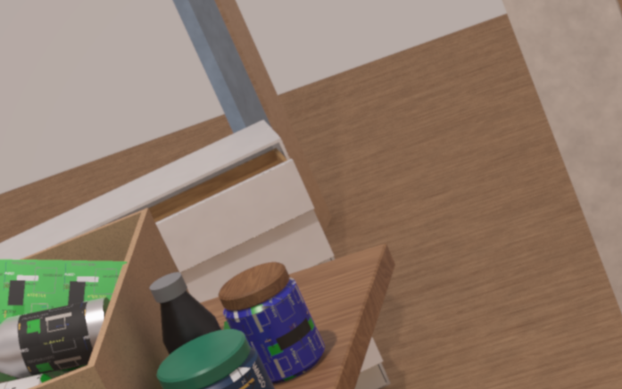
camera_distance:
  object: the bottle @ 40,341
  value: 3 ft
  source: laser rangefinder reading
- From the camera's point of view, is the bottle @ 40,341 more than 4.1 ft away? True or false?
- false
